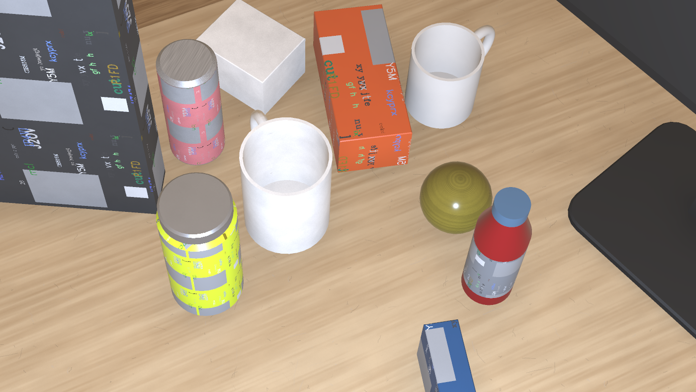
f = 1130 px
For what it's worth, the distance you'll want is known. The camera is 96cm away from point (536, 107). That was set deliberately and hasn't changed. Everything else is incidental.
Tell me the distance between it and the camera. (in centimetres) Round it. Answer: 96cm
